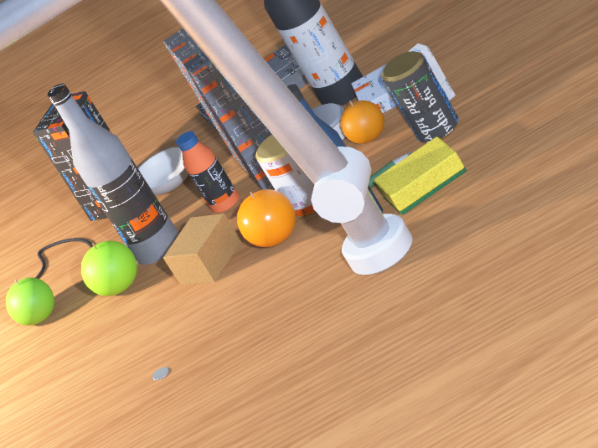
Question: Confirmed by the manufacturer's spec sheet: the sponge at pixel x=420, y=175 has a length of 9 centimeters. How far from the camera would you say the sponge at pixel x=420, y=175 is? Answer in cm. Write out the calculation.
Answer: True size ≈ 9.0 cm (as stated)
Edge pixels: (385, 199), (454, 151)
Size in the image = √((454 - 385)² + (199 - 151)²) = 84 px
Focal length ≈ 2910 px
Distance from the camera = focal length × true size / size in the image = 2910 × 9.0 / 84 = 311.8 cm
